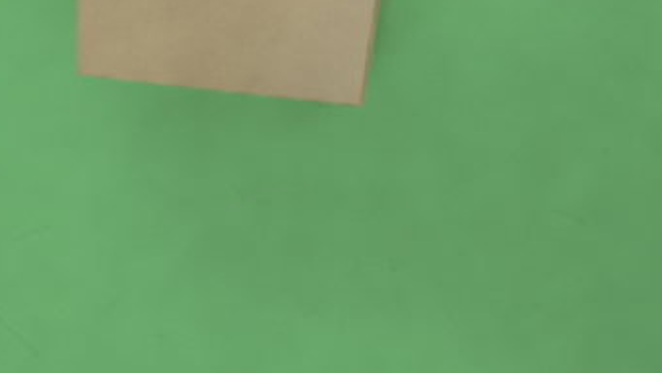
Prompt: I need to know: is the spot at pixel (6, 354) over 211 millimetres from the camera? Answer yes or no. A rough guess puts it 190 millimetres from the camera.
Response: yes

